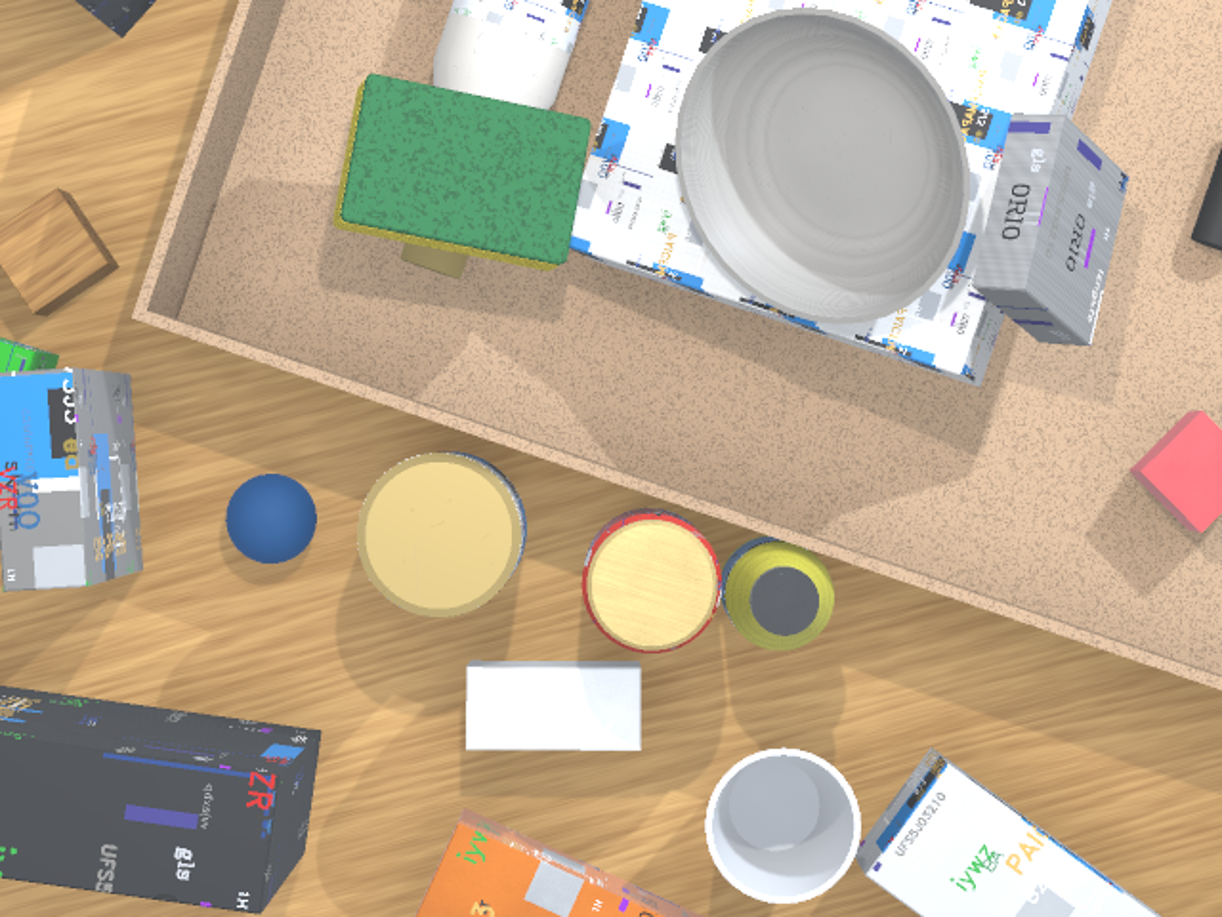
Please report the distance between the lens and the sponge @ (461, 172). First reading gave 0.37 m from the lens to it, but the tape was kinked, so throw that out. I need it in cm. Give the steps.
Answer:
Real size ≈ 10.7 cm
Endpoints: (347, 149), (577, 196)
Apparent size = √((577 − 347)² + (196 − 149)²) = 235 px
Focal length ≈ 3640 px
Depth = focal length × real size ÷ apparent size = 3640 × 10.7 ÷ 235 = 165.7 cm
